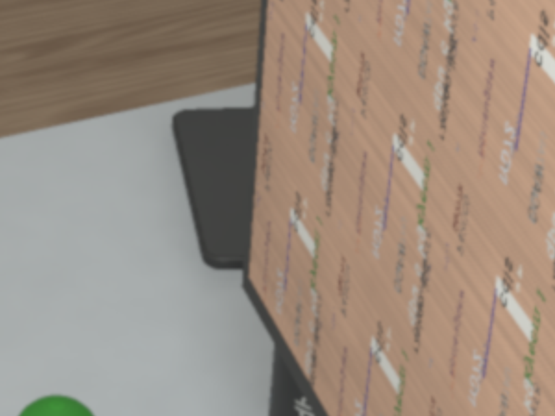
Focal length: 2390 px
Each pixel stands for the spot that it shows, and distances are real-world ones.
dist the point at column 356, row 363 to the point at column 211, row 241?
Roughly 34.7cm.

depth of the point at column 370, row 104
Roughly 80.7cm.

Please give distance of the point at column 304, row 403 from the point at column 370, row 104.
Roughly 25.4cm.

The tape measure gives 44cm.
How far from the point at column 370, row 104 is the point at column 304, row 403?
44cm.

